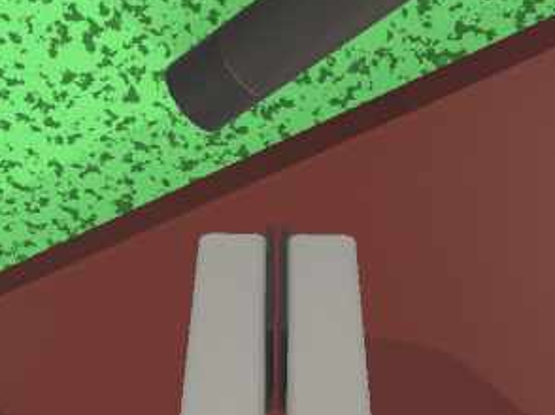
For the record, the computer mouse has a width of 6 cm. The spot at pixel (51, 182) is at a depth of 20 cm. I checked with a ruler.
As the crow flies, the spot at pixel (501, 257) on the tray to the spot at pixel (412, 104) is 6 cm.
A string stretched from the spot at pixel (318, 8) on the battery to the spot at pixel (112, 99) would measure 6 cm.
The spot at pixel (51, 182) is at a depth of 20 cm.
